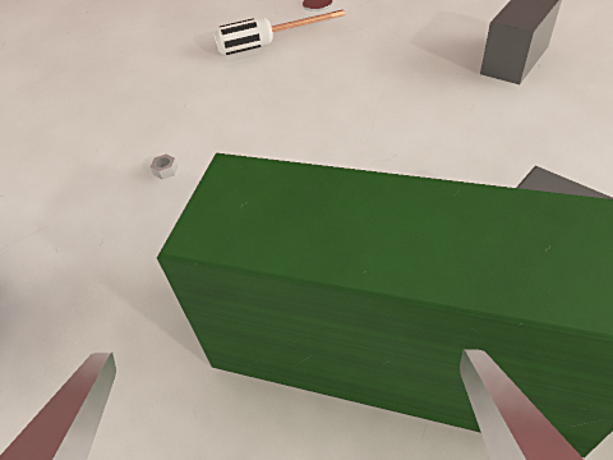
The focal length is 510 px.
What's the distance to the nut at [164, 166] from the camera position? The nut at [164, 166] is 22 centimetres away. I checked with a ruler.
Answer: 22 centimetres.
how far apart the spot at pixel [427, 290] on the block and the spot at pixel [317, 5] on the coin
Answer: Around 25 centimetres.
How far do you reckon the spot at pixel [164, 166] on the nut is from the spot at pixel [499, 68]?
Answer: Around 16 centimetres.
